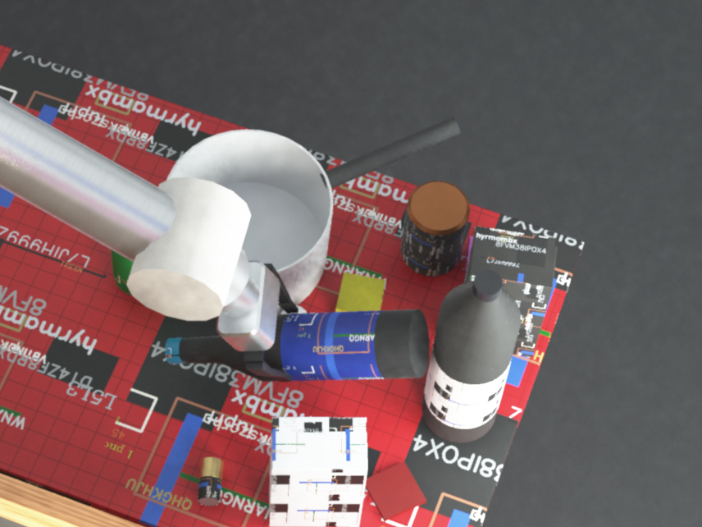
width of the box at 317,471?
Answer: Around 0.1m.
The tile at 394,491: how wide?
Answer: Around 0.05m.
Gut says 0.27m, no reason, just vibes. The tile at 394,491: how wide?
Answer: Around 0.05m.
